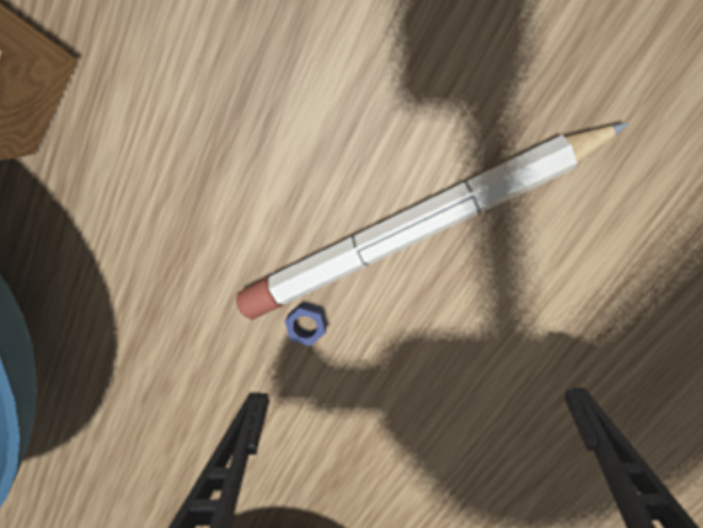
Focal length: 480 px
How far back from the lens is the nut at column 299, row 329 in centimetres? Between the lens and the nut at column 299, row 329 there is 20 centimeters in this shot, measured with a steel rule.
20

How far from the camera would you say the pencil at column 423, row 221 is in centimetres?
17.1

